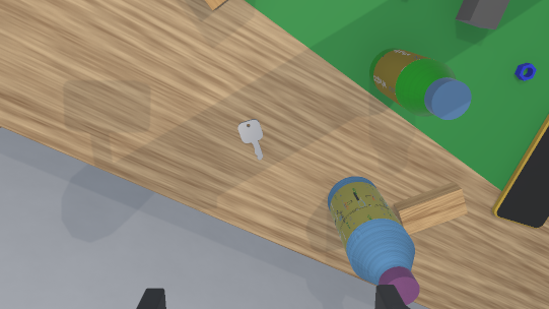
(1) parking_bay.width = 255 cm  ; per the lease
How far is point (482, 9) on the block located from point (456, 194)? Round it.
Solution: 20 cm
